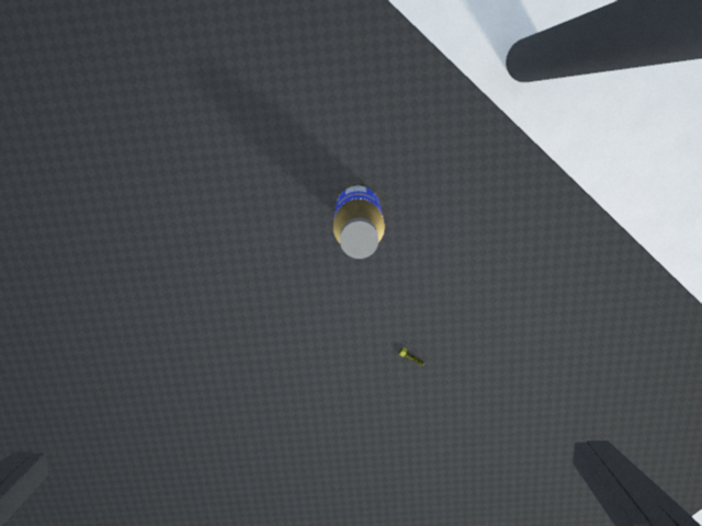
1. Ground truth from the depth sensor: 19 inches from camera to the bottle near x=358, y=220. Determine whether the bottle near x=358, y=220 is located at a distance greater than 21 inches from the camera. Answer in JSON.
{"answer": false}
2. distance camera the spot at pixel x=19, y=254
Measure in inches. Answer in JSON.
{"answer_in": 27}
